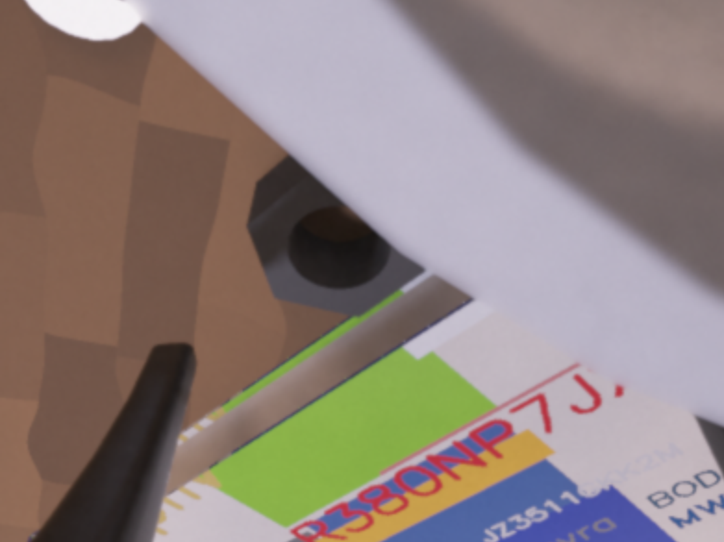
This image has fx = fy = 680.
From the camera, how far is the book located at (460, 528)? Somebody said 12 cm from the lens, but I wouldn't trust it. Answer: Around 15 cm.
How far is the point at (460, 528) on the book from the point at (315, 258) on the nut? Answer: Around 7.3 cm.
